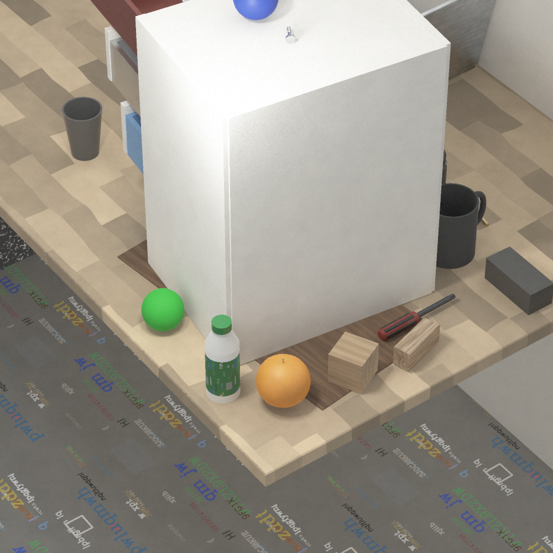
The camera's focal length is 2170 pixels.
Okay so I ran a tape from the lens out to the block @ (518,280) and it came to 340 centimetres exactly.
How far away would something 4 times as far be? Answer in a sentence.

That would be 1360 centimetres.

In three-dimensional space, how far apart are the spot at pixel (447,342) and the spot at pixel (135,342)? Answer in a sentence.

It comes to 48 centimetres.

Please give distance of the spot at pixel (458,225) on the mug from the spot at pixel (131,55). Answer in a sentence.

I get 58 centimetres.

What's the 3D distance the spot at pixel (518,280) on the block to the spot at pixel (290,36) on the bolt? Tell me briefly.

Straight line: 58 centimetres.

